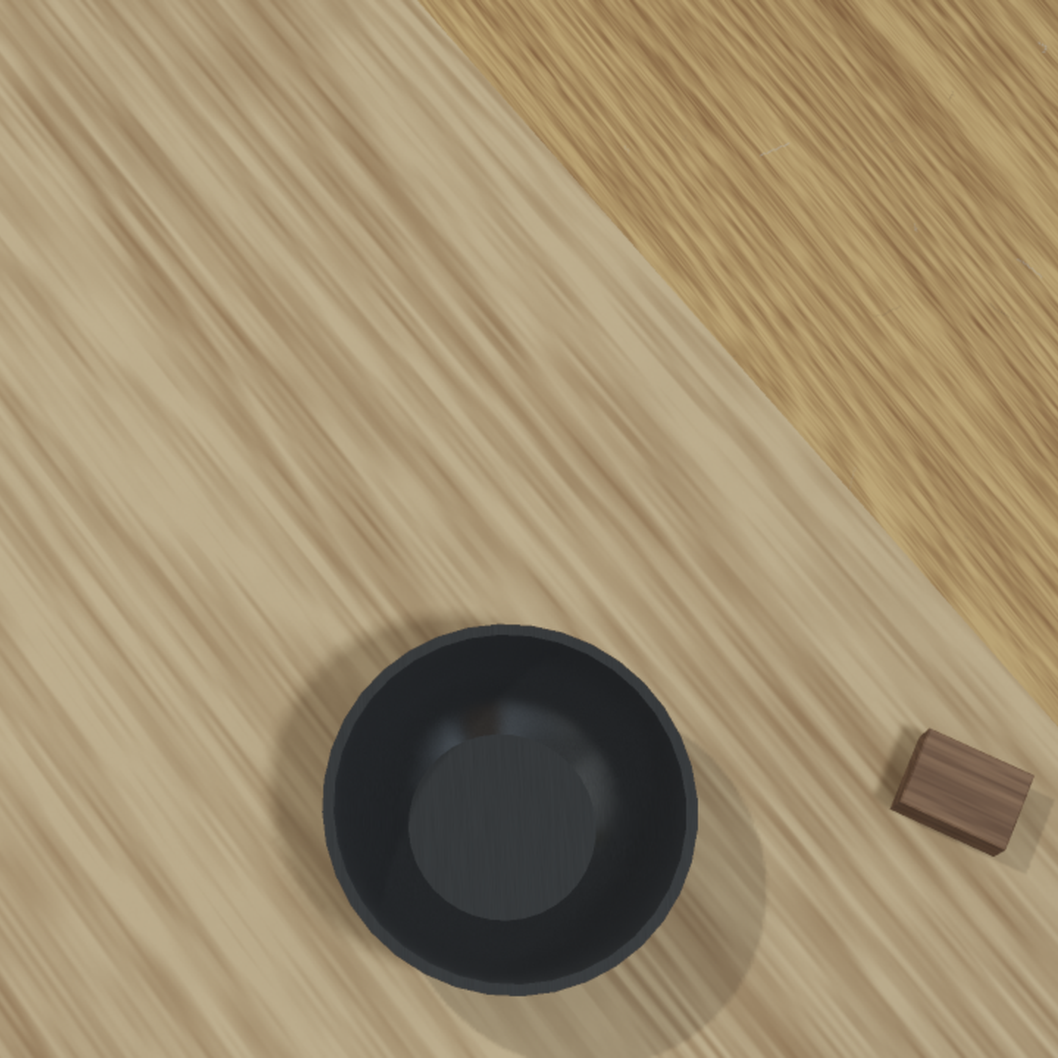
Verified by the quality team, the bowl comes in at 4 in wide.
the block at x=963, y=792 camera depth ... 24 in.
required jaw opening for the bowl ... 4 in.
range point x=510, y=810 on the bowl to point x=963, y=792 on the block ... 5 in.
